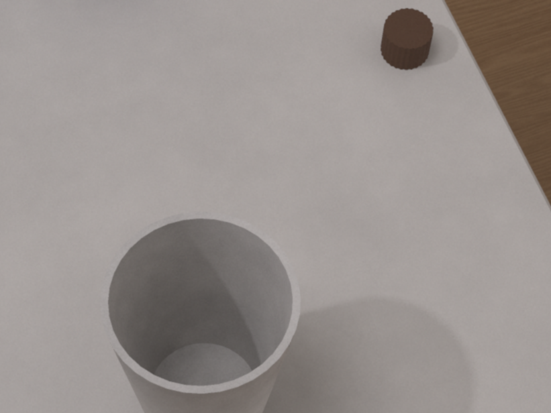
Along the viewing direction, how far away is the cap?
~0.725 m
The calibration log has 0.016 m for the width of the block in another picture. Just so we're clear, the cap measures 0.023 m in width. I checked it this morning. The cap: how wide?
0.023 m
